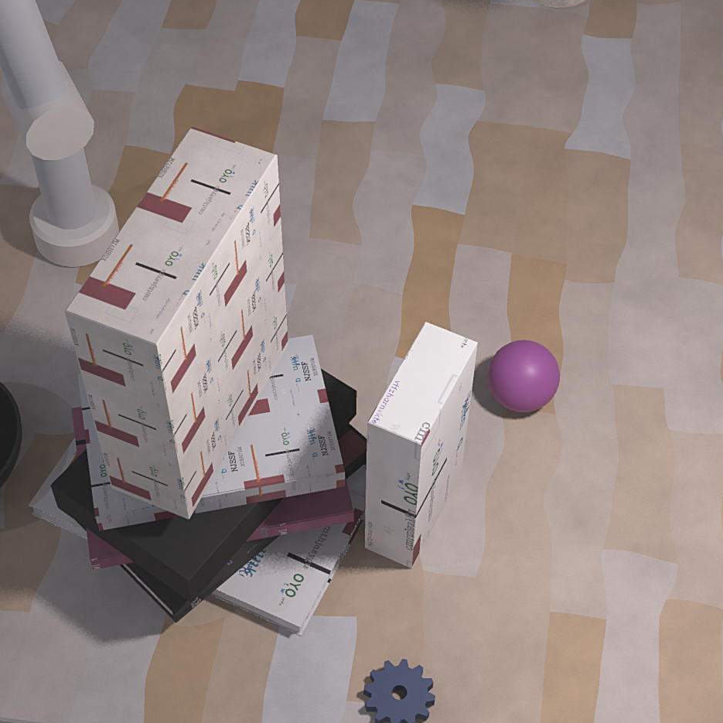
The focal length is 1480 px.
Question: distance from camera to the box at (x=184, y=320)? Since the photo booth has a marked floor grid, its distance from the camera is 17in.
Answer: 17in

